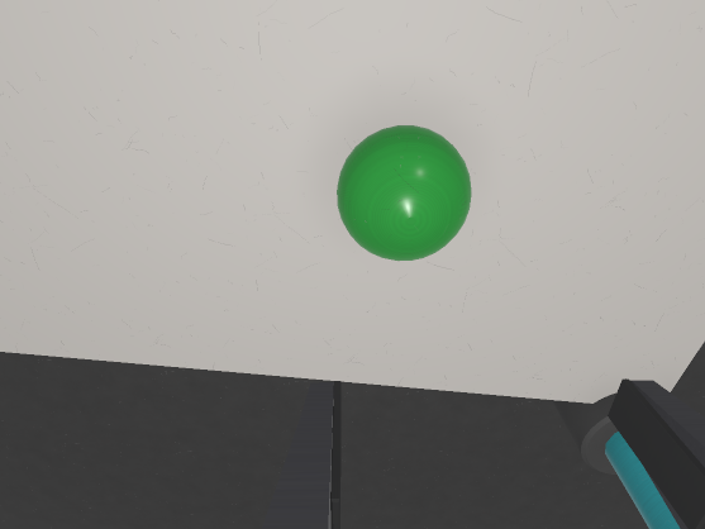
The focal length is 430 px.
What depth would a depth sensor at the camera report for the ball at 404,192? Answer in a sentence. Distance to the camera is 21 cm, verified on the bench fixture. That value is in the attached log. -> The distance between the lens and the ball at 404,192 is 21 cm.
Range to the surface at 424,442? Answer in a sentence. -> Relative to the camera, the surface at 424,442 sits at a depth of 153.5 cm.
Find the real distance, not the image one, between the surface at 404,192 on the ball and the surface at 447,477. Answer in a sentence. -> A string stretched from the surface at 404,192 on the ball to the surface at 447,477 would measure 169.8 cm.
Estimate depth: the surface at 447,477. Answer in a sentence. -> The z-distance from the camera to the surface at 447,477 is 163.2 cm.
